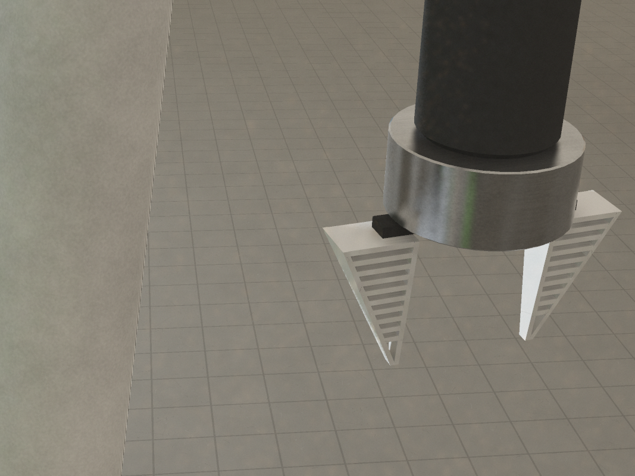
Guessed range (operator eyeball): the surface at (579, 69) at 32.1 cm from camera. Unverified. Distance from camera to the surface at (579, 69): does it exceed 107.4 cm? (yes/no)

Yes

